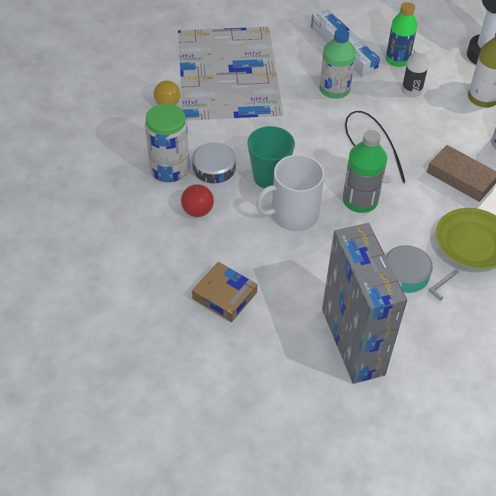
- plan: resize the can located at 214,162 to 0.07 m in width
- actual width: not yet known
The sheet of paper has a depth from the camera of 1.86 m.
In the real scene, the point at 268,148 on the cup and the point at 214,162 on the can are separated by 0.11 m, point to point.
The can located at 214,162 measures 0.08 m across.
